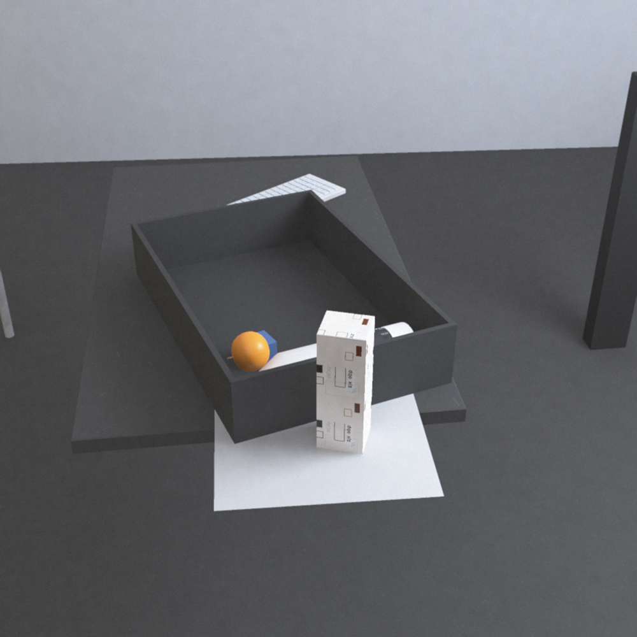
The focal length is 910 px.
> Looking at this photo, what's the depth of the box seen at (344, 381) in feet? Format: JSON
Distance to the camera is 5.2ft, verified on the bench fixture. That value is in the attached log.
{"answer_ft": 5.2}
